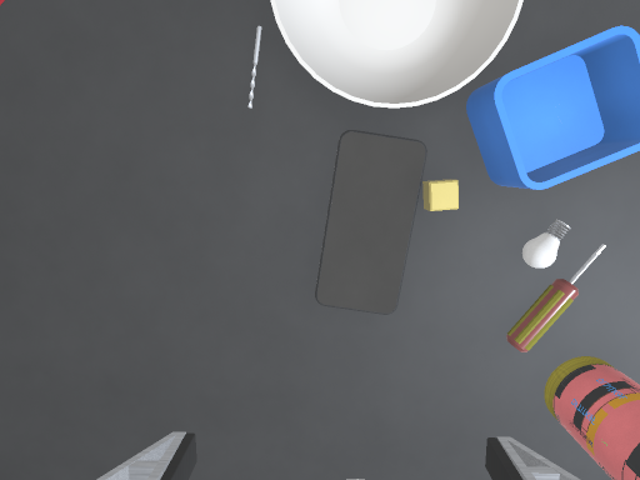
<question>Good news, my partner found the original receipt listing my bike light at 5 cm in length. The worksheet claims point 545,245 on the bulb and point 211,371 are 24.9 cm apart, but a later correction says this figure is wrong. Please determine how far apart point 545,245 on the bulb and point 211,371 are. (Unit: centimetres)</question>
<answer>30.7 cm</answer>
